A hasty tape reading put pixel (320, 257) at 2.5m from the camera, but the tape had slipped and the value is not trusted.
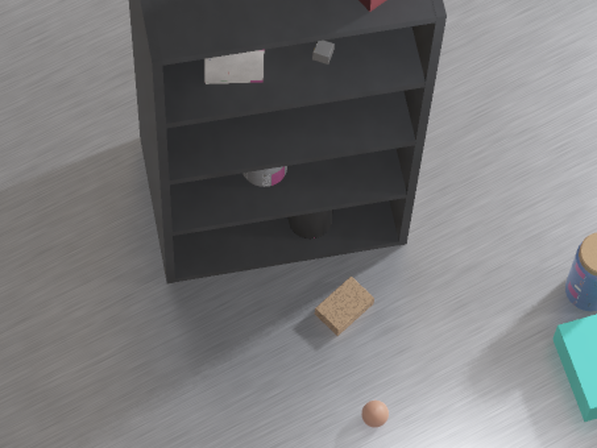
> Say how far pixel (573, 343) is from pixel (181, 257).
0.6m
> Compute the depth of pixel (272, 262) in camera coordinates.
3.3m
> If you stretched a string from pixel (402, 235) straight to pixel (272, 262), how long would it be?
0.2m
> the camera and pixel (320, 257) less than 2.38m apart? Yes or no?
No
